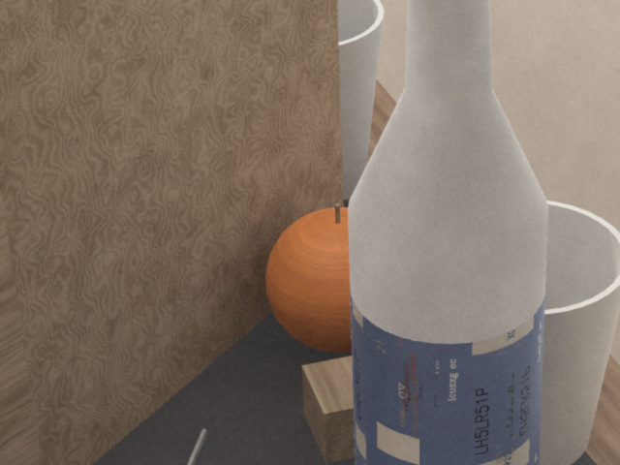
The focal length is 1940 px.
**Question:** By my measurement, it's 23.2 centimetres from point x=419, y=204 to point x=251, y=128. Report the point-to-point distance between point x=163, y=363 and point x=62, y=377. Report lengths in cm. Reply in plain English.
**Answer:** The vector from point x=163, y=363 to point x=62, y=377 has a length of 7.3 centimetres.

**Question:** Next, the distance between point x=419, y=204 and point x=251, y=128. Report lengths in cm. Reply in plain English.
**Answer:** Between point x=419, y=204 and point x=251, y=128, the distance is 23.2 centimetres.

